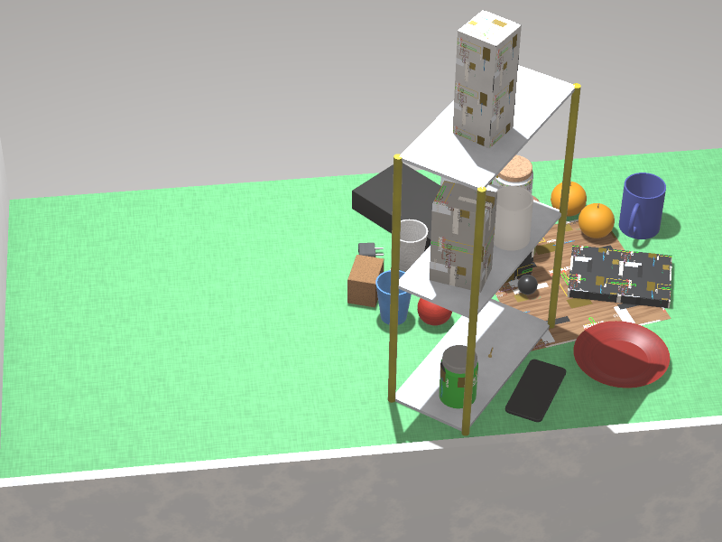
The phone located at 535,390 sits 3.31 meters from the camera.
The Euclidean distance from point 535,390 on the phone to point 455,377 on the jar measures 0.18 meters.
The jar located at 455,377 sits 3.21 meters from the camera.
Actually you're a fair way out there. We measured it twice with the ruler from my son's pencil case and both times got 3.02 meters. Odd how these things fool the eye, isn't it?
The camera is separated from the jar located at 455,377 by 3.02 meters.
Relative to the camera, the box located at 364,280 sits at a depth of 3.25 meters.
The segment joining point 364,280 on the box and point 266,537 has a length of 0.54 meters.
